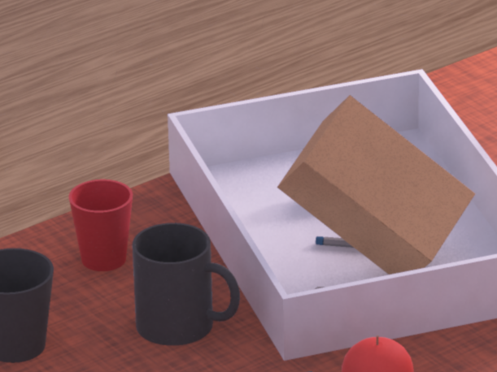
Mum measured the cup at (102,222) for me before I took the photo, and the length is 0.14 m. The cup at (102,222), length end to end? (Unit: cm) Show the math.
Real span ~ 14.0 cm (your figure)
No estimate is needed, so the answer is 14.0 cm.
